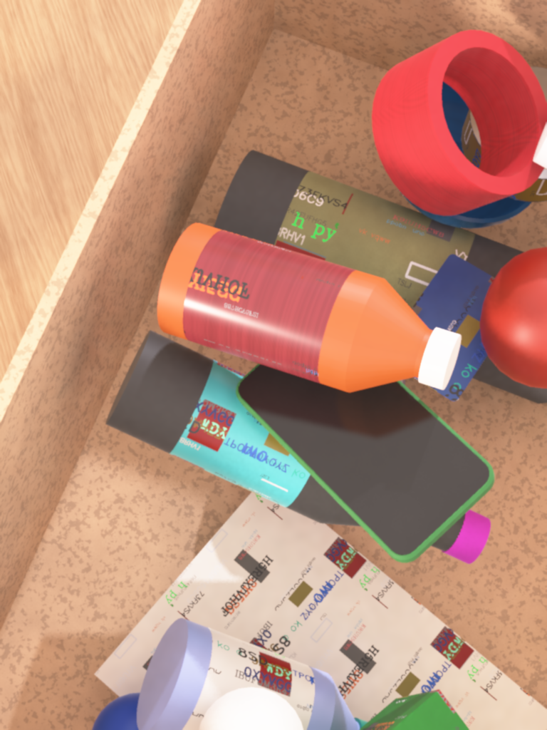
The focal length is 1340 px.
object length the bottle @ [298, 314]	159 mm
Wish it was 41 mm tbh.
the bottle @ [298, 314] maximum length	159 mm
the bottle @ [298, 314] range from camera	687 mm
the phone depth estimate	713 mm
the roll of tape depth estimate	736 mm
